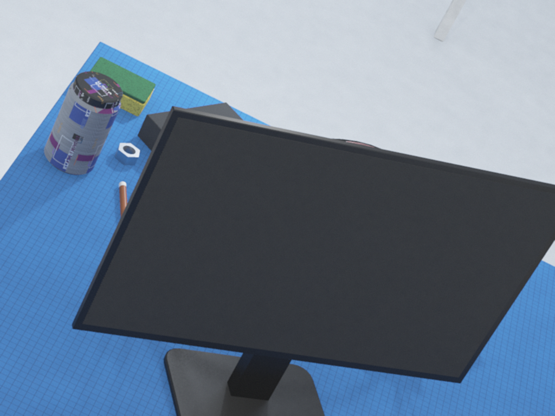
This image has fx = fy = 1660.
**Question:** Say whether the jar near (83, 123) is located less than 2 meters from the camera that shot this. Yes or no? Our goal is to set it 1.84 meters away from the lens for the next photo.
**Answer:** no

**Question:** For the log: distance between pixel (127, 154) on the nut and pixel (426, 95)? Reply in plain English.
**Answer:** Straight-line distance, pixel (127, 154) on the nut to pixel (426, 95): 2.37 meters.

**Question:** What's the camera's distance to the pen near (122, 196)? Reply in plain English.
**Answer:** The distance from the camera to the pen near (122, 196) is 2.41 meters.

